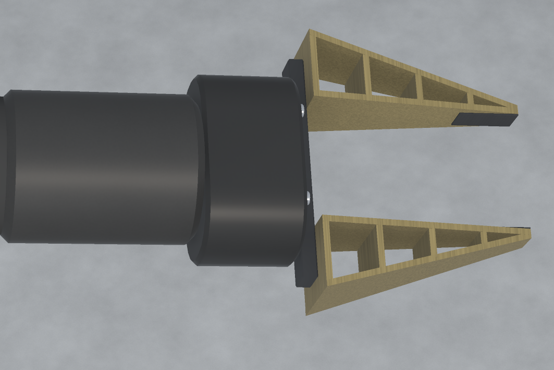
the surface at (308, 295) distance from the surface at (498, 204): 150 centimeters
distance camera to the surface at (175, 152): 74 centimeters
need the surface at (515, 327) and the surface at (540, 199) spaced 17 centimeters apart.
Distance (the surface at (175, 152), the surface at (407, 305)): 144 centimeters
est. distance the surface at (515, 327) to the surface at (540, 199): 18 centimeters
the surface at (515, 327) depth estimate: 215 centimeters
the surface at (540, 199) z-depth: 226 centimeters
